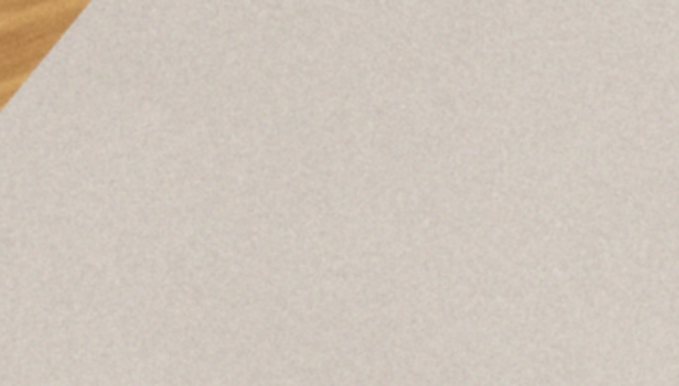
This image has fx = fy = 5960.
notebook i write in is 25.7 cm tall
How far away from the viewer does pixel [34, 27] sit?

111.6 cm

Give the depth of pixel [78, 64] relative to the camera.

47 cm

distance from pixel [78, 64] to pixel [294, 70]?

1.8 cm

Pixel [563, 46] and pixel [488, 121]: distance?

1 cm

